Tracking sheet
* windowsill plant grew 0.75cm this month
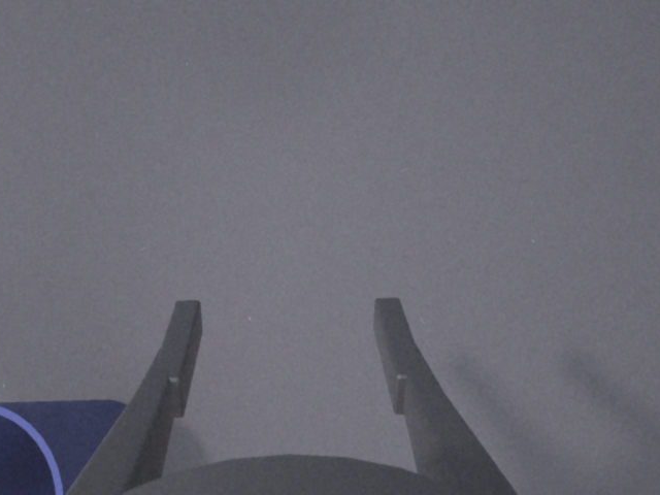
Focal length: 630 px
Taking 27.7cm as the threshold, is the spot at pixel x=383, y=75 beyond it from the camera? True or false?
true

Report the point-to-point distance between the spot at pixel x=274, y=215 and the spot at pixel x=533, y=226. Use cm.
approximately 13.3cm

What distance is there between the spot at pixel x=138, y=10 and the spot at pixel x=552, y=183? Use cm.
approximately 25.2cm

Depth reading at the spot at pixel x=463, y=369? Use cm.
approximately 31.8cm

